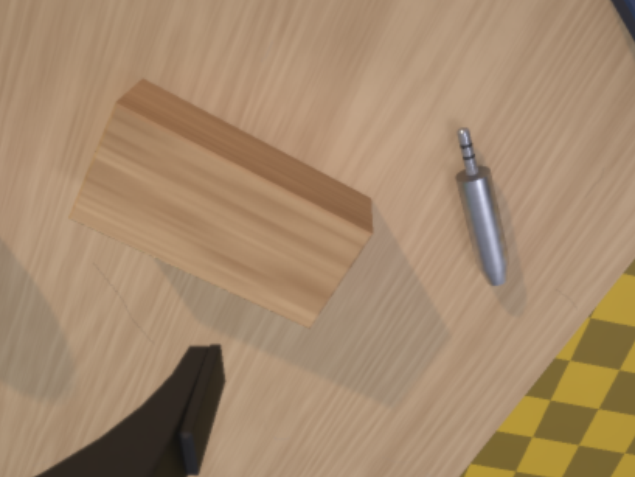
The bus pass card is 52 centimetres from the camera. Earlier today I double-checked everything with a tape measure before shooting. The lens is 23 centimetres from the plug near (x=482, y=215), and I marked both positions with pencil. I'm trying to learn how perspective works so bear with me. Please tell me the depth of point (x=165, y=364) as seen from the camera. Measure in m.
0.286 metres

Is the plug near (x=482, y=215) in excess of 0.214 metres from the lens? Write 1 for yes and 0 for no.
1

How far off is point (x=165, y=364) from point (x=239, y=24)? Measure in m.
0.15 metres

